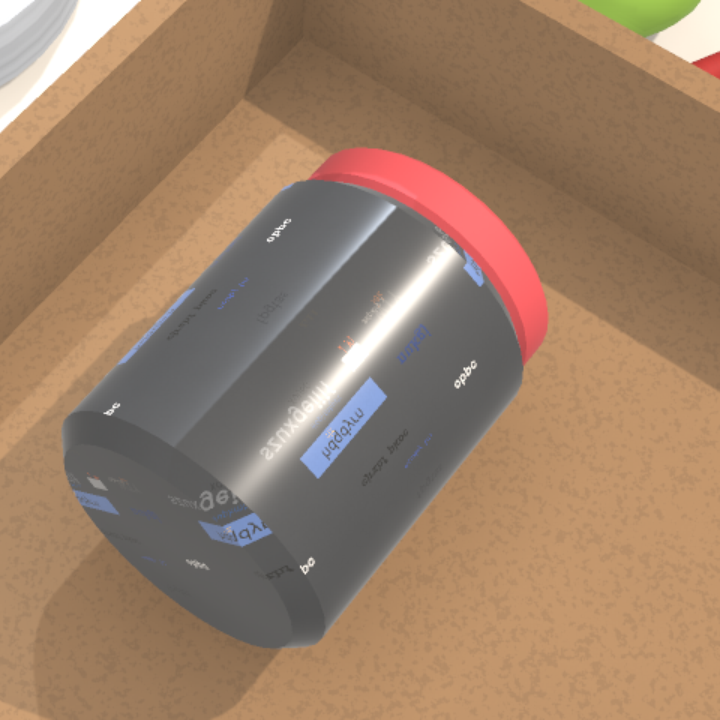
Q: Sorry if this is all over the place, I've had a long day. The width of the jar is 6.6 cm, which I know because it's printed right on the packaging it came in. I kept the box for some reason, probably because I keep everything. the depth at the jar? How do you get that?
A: Actual span = 6.6 cm (given)
Edges: (195, 282), (433, 498)
Span in pixels = √((433 - 195)² + (498 - 282)²) = 321 px
Focal length ≈ 1800 px
Distance from the camera = focal length · actual span / span in pixels = 1800 · 6.6 / 321 = 37.0 cm
